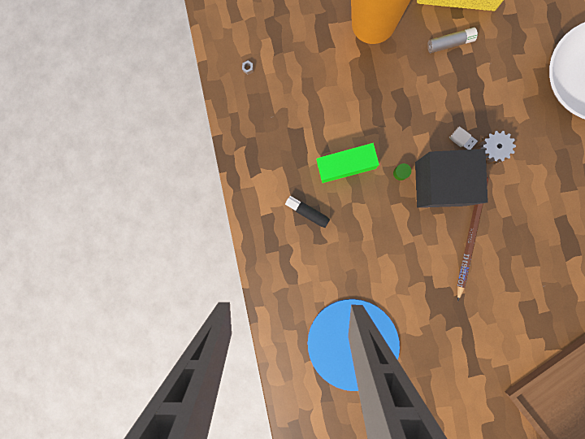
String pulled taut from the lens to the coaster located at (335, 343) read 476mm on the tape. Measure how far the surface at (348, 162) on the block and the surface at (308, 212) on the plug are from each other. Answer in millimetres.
89mm.
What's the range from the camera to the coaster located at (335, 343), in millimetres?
476mm.
